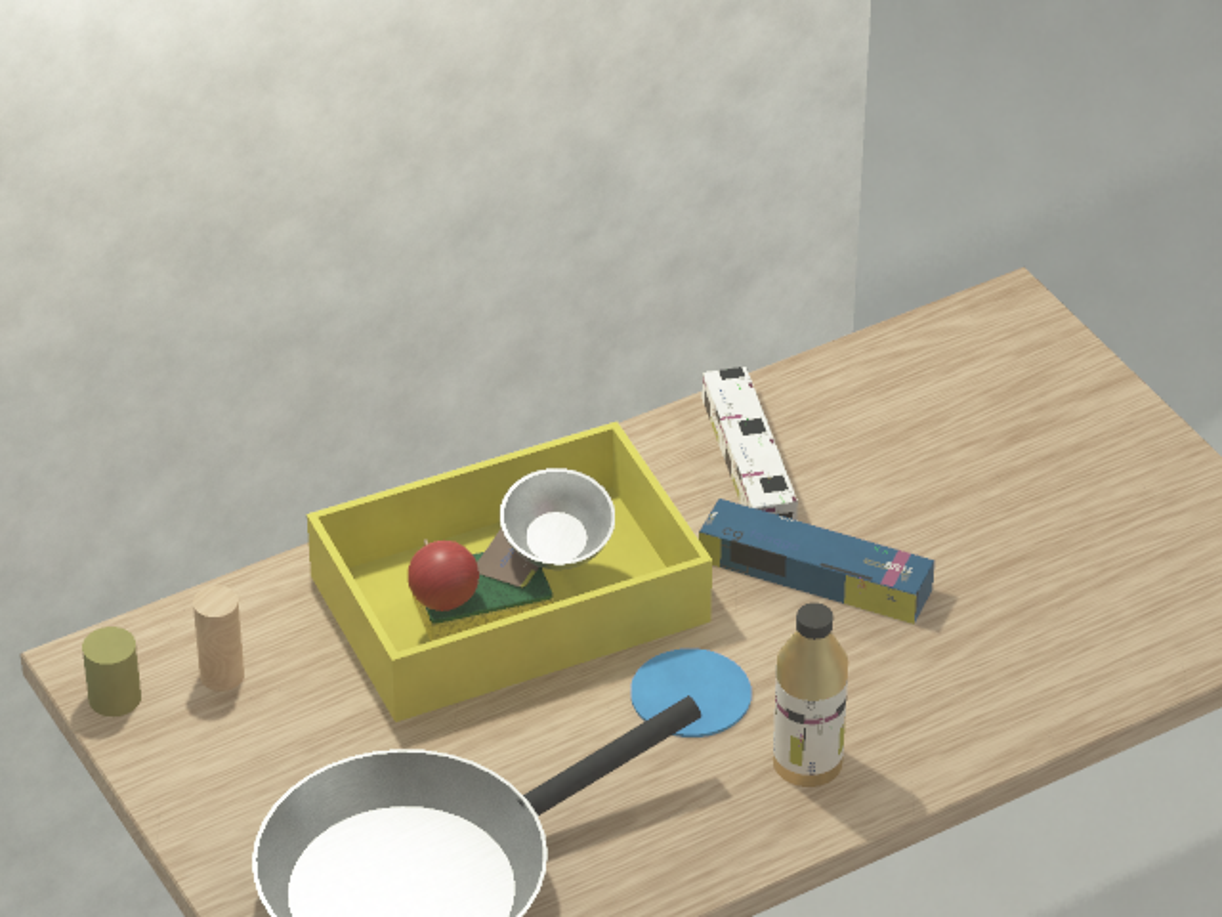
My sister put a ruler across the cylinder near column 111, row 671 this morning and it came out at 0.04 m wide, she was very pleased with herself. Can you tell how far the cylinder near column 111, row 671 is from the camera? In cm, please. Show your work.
Actual size ≈ 4.0 cm (as stated)
Opposite edges: (87, 674), (138, 668)
Size in pixels = √((138 - 87)² + (674 - 668)²) = 51 px
Focal length ≈ 4010 px
Depth = focal length × actual size / size in pixels = 4010 × 4.0 / 51 = 314.5 cm
